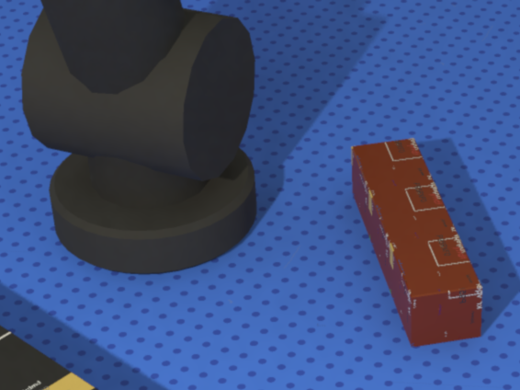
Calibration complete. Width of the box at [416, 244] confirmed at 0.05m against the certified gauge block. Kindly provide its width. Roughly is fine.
0.05m.

